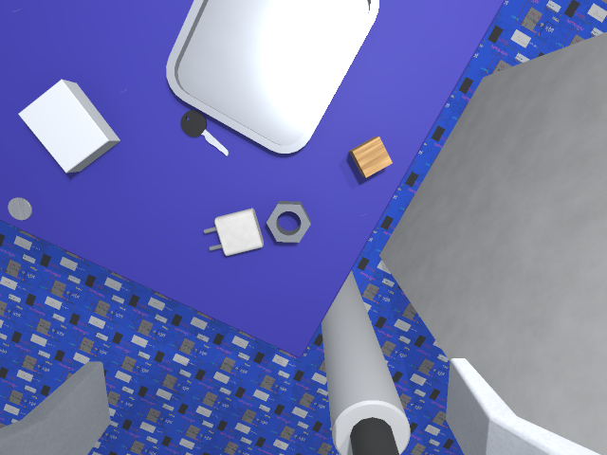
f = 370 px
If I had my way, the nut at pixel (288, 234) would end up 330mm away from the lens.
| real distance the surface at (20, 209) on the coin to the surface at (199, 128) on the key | 208mm |
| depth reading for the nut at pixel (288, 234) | 376mm |
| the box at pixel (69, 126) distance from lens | 346mm |
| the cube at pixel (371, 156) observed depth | 348mm |
